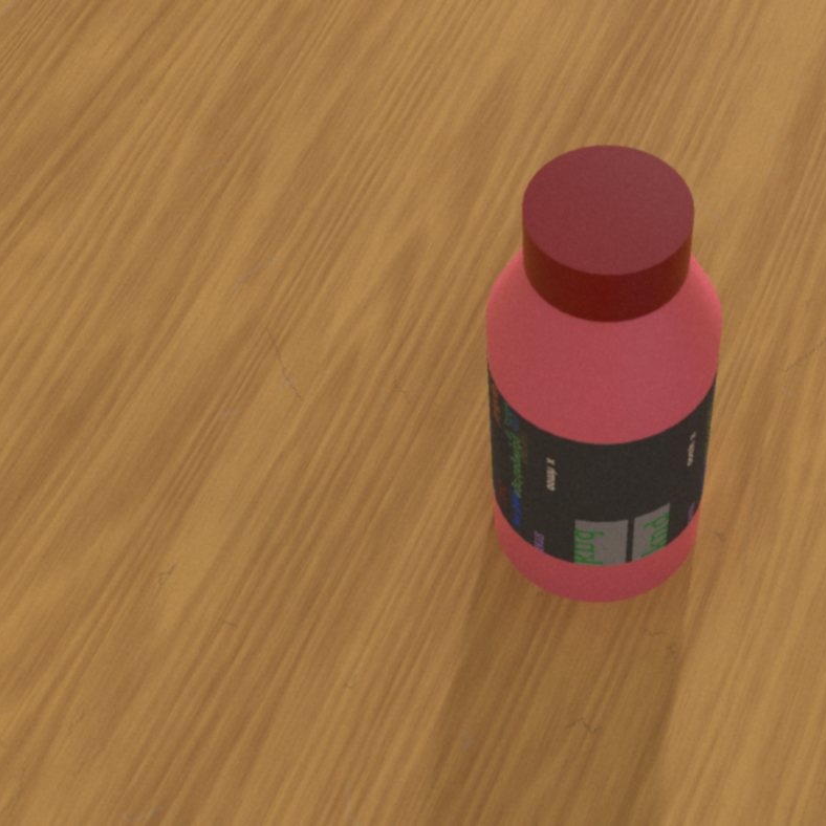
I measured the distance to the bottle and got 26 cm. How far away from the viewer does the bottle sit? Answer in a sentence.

The distance between the lens and the bottle is 26 cm.

